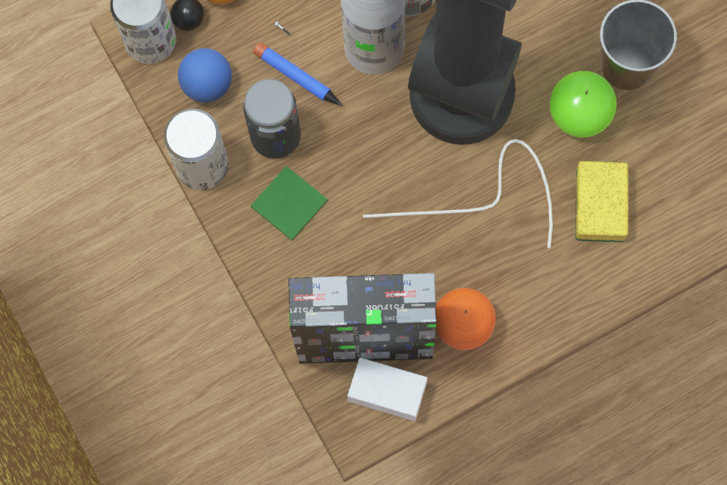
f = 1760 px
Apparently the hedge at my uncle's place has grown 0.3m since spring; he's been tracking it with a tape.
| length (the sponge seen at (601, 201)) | 0.1m |
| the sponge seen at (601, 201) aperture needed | 0.06m |
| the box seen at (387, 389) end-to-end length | 0.08m |
